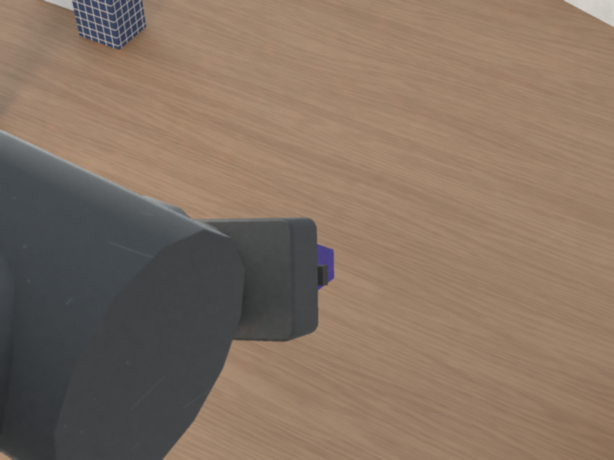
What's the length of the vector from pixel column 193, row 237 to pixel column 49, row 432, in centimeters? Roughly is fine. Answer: 7 centimeters
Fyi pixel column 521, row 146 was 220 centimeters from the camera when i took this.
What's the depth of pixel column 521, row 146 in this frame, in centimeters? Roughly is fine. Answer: 220 centimeters
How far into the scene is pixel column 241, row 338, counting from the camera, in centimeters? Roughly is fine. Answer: 45 centimeters
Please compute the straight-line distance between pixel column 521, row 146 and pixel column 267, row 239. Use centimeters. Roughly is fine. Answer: 183 centimeters
